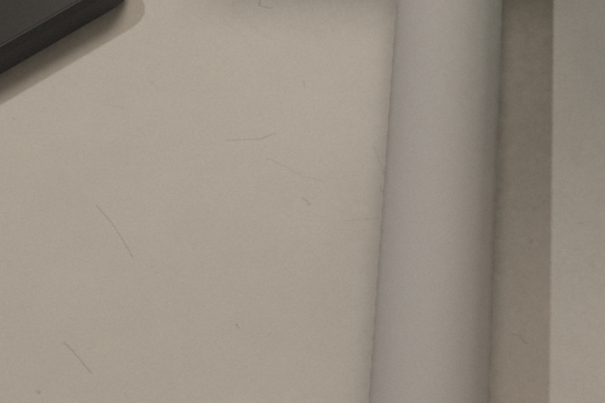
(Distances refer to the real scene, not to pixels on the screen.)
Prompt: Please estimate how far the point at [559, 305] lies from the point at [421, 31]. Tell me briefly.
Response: roughly 77 millimetres

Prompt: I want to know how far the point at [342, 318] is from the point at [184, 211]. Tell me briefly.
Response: Around 50 millimetres.

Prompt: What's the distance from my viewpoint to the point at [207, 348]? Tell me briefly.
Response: Maybe 711 millimetres.

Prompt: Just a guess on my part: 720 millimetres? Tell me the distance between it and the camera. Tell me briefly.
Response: Close to 711 millimetres.

